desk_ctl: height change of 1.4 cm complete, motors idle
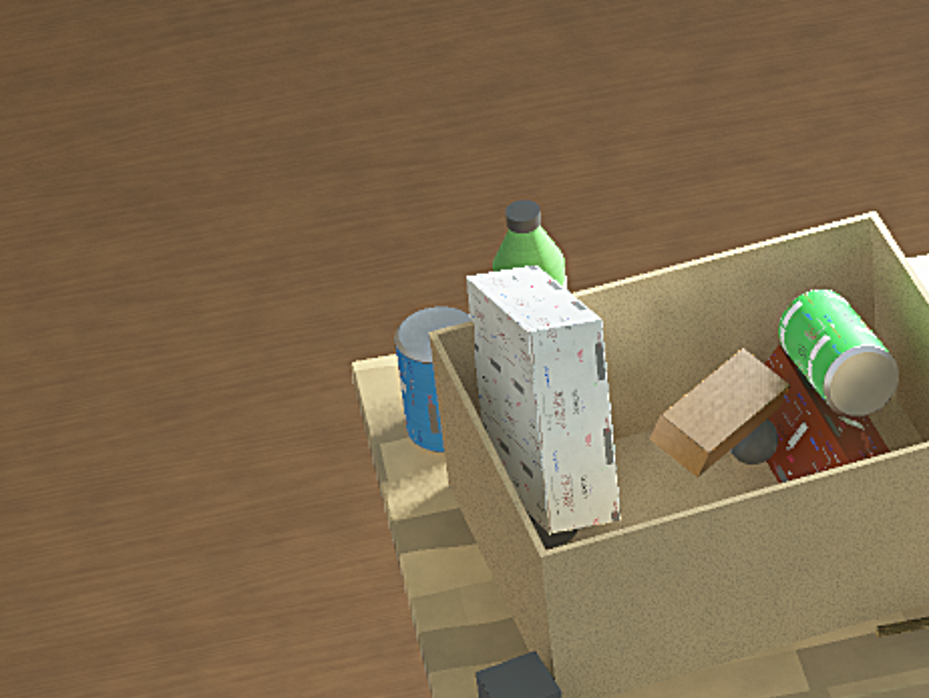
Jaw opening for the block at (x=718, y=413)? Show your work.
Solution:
Depth ~ 328.8 cm
Endpoints: (698, 386), (740, 437)
Size in the image = sqrt((740 - 698)**2 + (437 - 386)**2) = 66 px
Focal length ~ 4000 px
Physical size = depth * size in the image / focal length = 328.8 * 66 / 4000 = 5.4 cm
